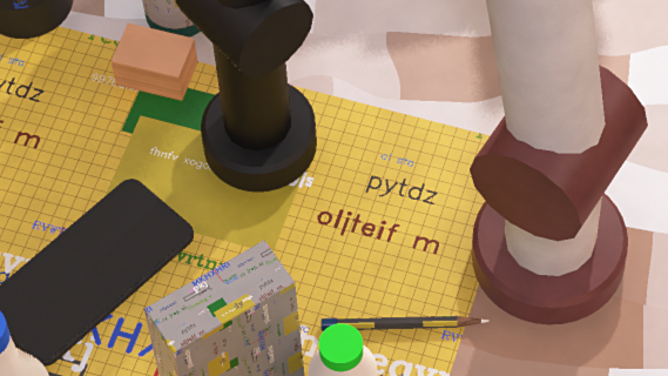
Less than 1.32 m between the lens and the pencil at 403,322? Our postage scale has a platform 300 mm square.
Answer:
no
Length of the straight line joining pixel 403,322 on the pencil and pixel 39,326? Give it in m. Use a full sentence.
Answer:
The vector from pixel 403,322 on the pencil to pixel 39,326 has a length of 0.27 m.
